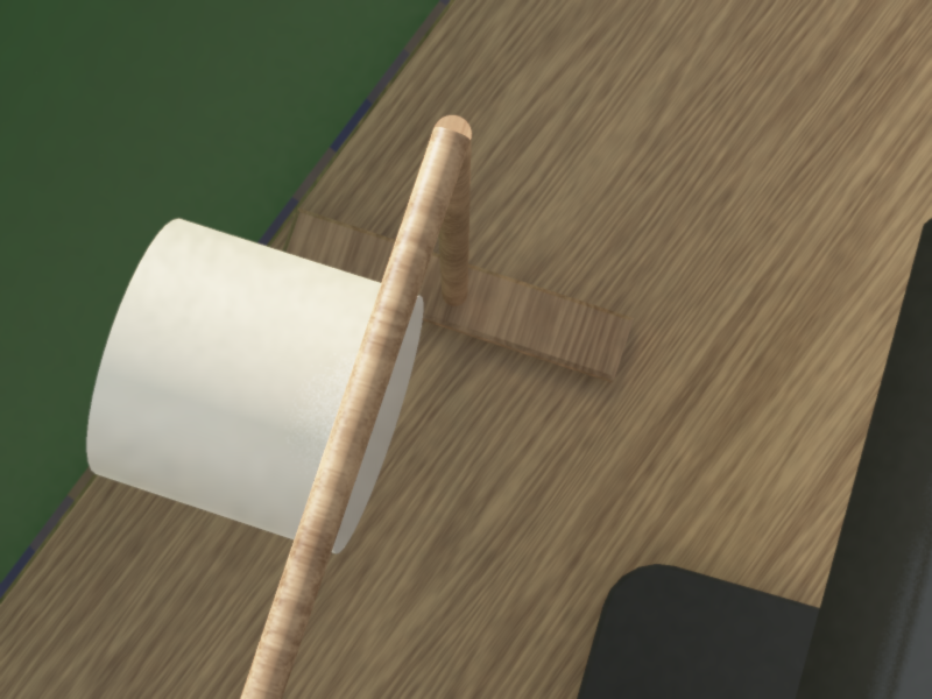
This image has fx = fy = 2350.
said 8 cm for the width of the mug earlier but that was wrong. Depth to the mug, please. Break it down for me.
Physical span ≈ 7.6 cm
Edge pixels: (110, 336), (337, 411)
Span in the image = sqrt((337 - 110)^2 + (411 - 336)^2) = 239 px
Depth = focal length * physical span / span in the image = 2350 * 7.6 / 239 = 74.7 cm
